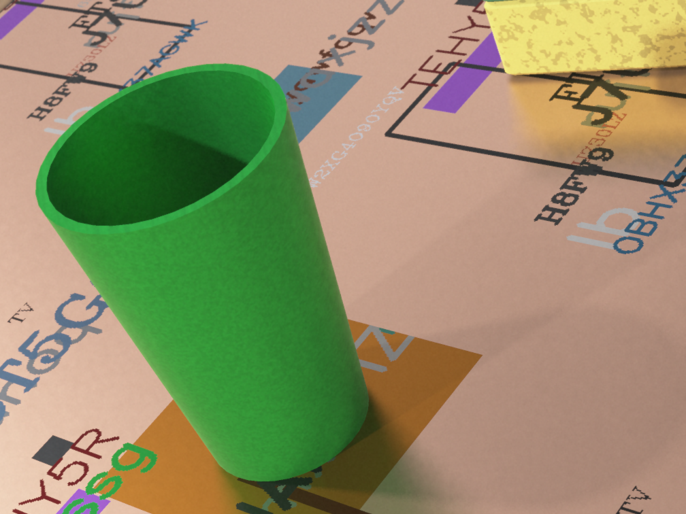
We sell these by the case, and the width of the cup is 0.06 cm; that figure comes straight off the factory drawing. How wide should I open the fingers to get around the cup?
About 0.06 meters, going by the photo. Is 0.06 cm a typo?
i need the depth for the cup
0.44 meters
